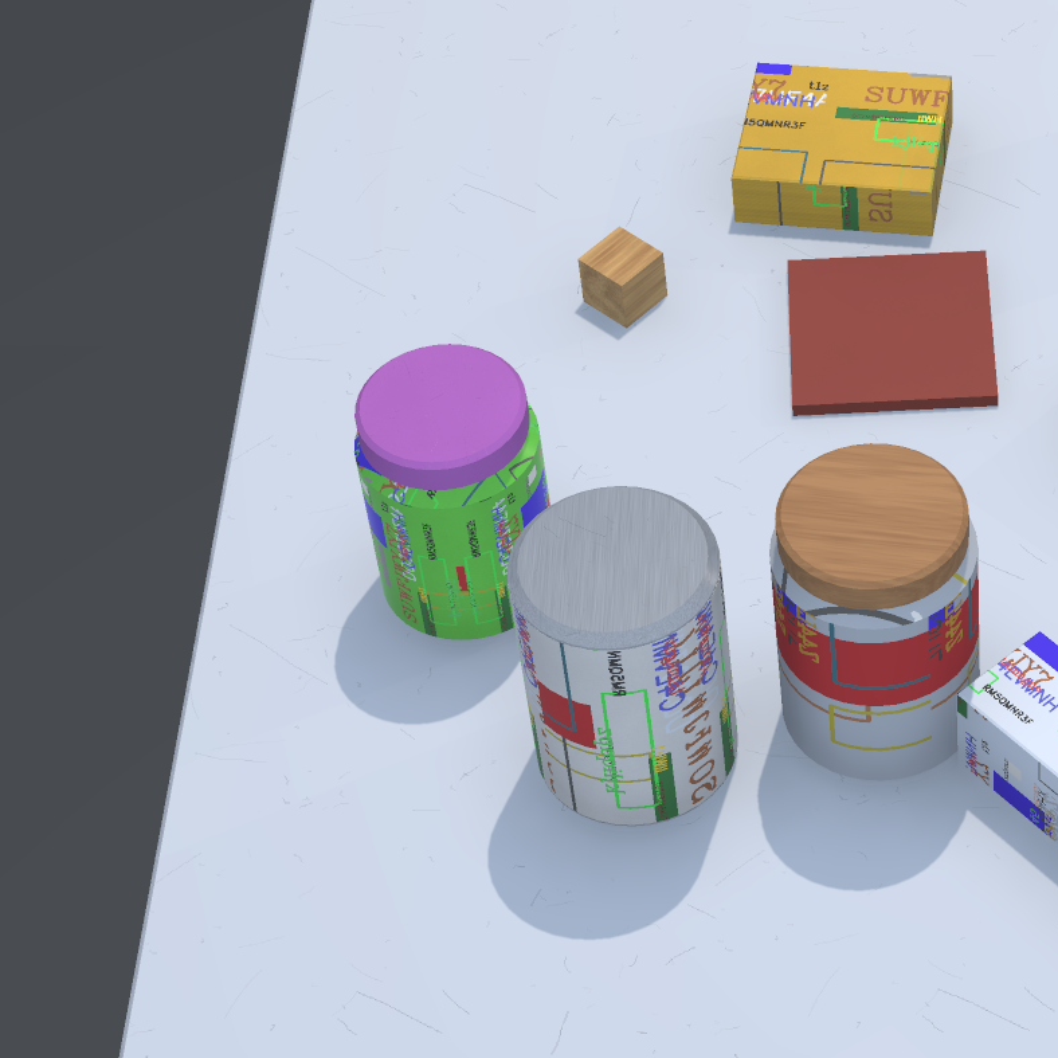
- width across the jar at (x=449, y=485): 0.07 m
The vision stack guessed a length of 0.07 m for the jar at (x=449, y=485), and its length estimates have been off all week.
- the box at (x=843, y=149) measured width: 0.09 m
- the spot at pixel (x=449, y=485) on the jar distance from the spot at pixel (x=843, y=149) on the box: 0.28 m
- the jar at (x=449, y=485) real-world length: 0.11 m
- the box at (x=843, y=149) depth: 1.5 m
